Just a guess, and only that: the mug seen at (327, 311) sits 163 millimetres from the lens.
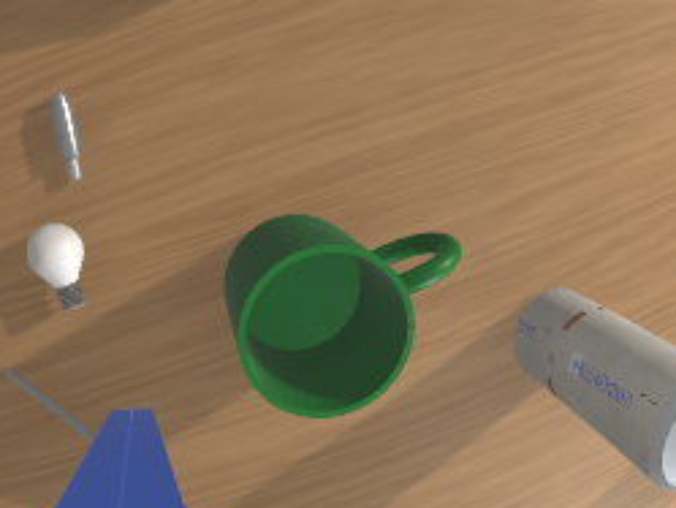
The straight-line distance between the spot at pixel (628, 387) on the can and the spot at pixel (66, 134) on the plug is 271 millimetres.
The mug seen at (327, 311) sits 326 millimetres from the camera.
